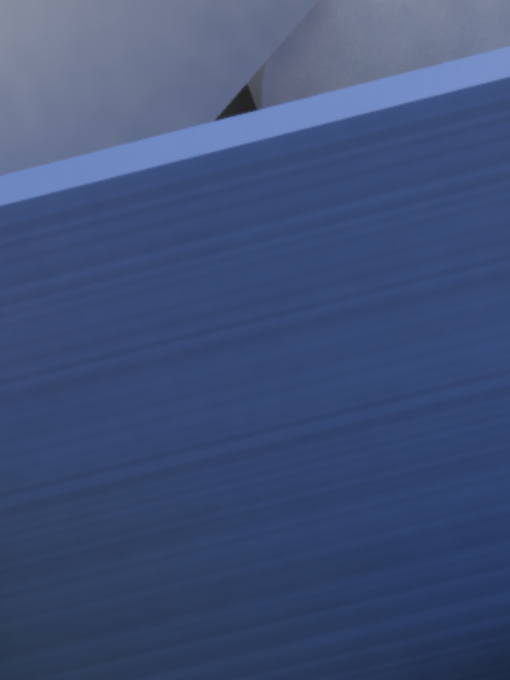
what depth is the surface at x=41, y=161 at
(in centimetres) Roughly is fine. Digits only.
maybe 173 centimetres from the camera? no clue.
72

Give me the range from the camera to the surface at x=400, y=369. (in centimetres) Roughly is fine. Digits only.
69

